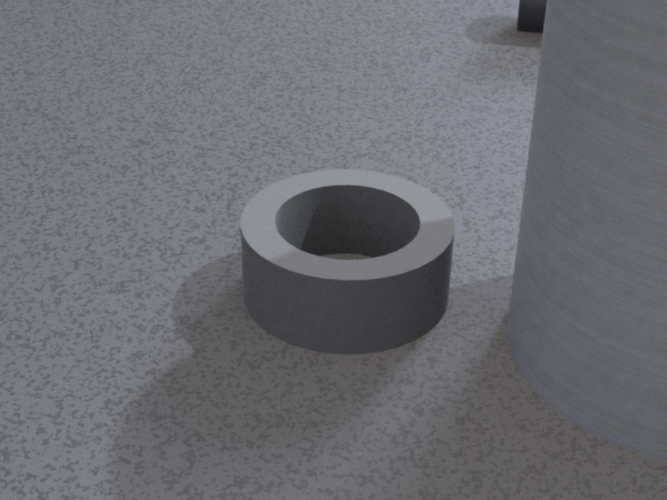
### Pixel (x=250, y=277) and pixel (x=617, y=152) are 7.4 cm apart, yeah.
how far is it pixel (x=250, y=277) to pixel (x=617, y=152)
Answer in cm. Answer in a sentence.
It's 7.4 cm.

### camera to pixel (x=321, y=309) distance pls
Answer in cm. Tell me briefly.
19.6 cm.

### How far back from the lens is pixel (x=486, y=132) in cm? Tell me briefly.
Depth: 27.6 cm.

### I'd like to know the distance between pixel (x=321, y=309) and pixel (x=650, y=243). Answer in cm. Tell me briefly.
6 cm

